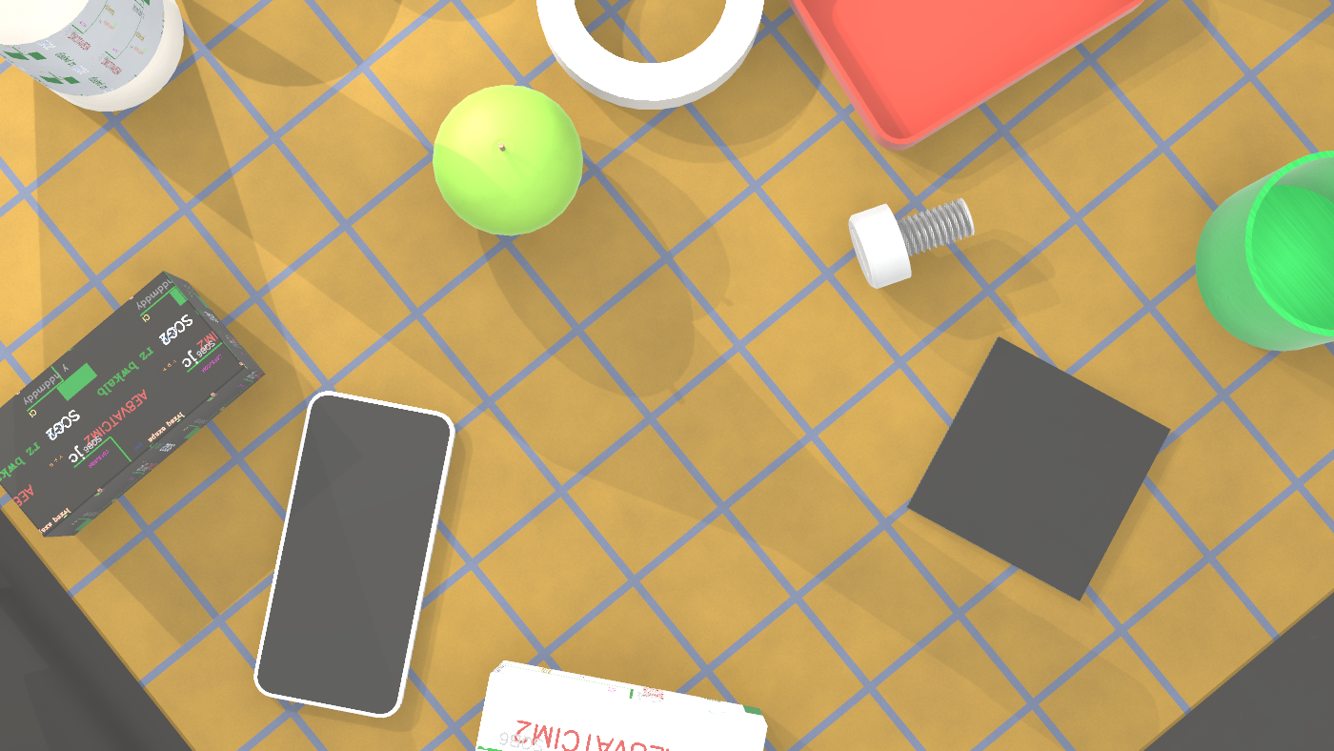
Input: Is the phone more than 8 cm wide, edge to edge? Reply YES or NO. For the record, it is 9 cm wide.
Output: YES
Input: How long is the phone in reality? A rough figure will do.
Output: Approx. 19 cm
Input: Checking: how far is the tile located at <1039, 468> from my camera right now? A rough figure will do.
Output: Approx. 124 cm
